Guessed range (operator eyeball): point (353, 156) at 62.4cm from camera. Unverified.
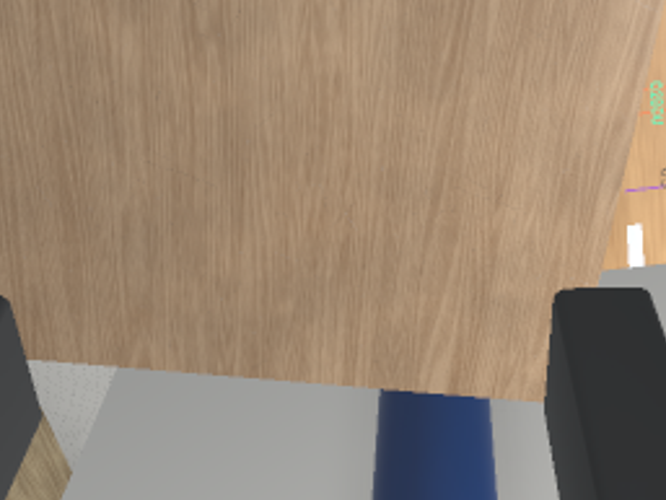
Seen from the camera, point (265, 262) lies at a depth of 51.5cm.
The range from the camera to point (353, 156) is 46.8cm.
